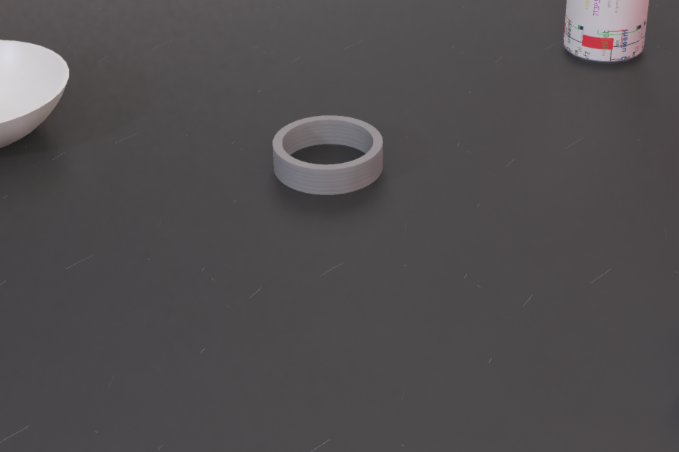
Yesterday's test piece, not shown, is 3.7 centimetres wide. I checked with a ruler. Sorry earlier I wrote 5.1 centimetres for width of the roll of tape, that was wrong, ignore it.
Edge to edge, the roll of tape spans 8.9 centimetres.
